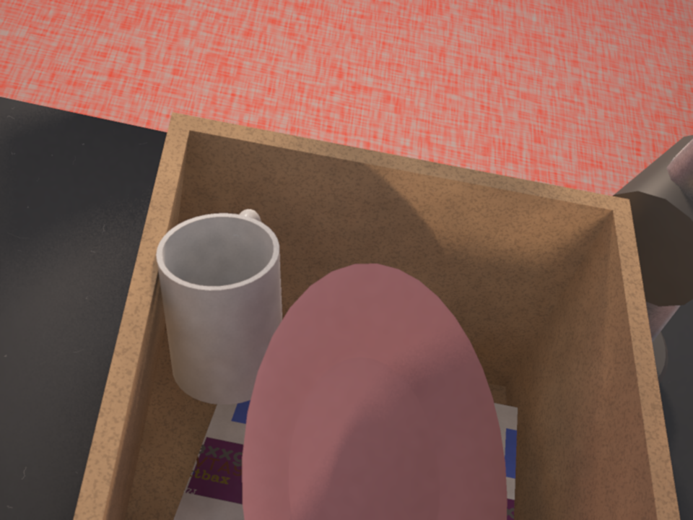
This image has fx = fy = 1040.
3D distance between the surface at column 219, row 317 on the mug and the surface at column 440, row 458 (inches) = 7
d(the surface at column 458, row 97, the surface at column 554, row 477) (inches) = 55
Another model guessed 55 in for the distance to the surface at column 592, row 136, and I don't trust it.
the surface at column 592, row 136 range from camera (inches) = 79
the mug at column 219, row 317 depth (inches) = 22
